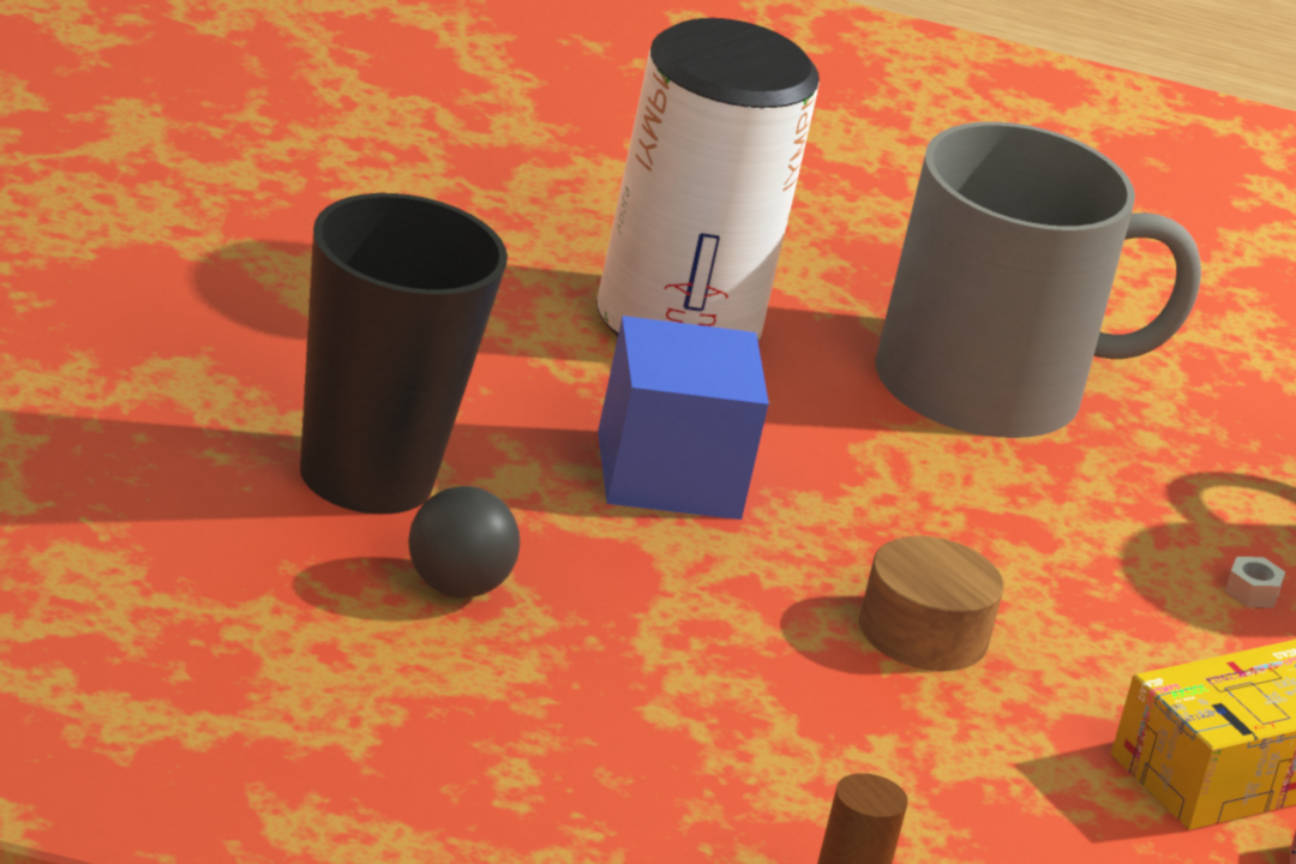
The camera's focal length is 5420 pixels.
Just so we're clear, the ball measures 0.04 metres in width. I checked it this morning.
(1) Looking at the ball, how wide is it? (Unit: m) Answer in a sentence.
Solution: No need to estimate: it's 0.04 metres.
